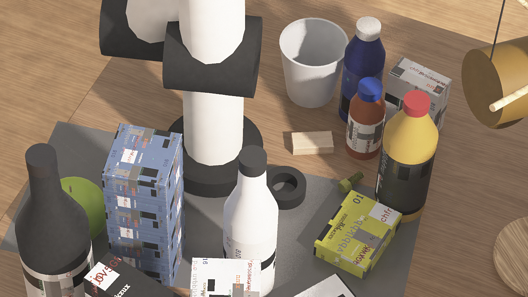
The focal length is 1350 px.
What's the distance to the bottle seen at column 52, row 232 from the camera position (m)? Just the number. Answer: 1.36
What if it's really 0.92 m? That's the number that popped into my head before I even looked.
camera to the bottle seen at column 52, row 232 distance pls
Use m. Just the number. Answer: 1.36
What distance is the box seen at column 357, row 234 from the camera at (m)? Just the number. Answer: 1.59
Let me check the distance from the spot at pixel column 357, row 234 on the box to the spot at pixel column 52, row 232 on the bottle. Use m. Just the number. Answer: 0.4
